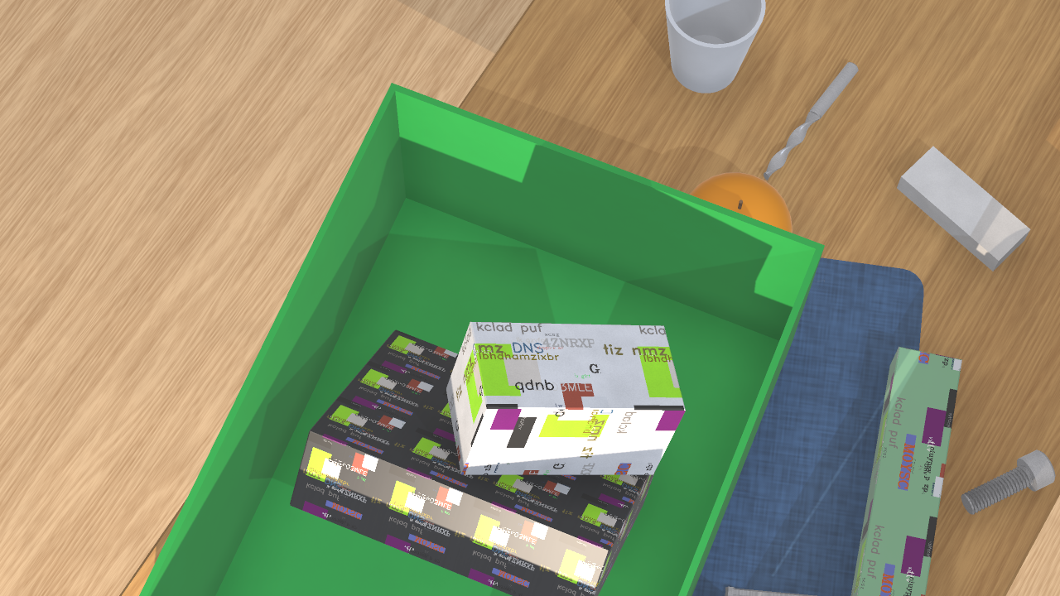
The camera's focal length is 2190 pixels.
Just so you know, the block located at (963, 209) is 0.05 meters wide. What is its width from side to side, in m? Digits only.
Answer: 0.05
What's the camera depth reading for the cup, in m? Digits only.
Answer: 2.04
